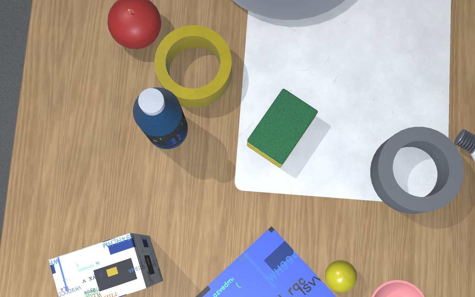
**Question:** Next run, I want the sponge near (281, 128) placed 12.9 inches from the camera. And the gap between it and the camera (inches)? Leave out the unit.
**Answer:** 32.1

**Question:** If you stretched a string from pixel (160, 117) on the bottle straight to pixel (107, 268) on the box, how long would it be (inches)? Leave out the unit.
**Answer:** 7.3

